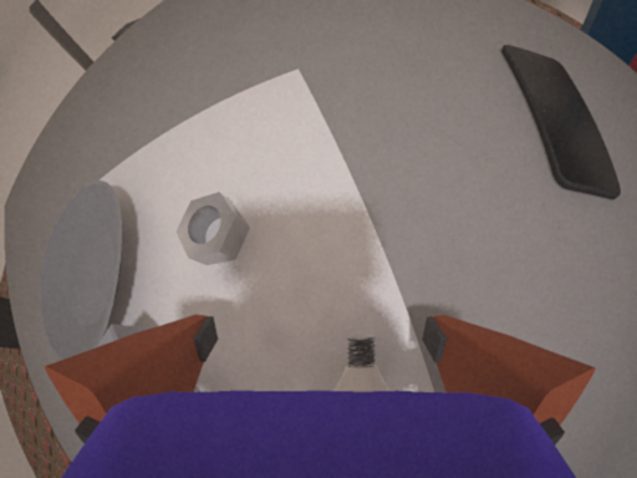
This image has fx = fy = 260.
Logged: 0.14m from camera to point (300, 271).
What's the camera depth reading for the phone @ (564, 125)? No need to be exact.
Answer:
About 0.13m
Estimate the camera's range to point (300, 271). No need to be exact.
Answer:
0.14m
